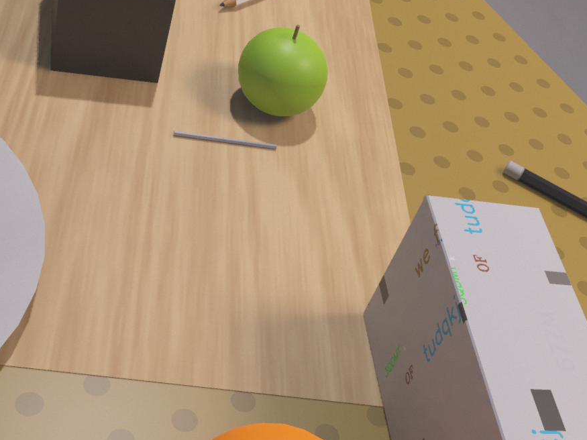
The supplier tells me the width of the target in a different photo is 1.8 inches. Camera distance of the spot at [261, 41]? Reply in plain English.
Roughly 22.6 inches from the viewpoint.
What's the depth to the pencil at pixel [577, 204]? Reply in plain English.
It's about 24.3 inches away.
